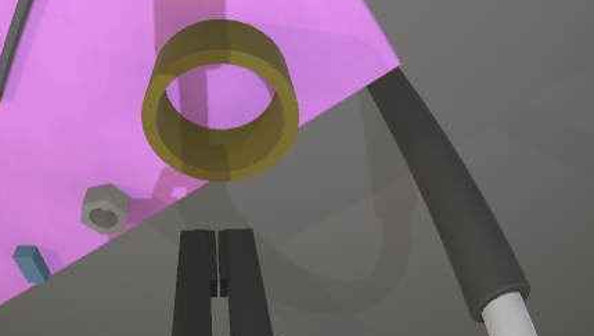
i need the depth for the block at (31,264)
Approximately 0.355m
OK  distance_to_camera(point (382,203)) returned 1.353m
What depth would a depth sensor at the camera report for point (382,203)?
1.353m
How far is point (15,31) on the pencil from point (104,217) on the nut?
Approximately 0.172m
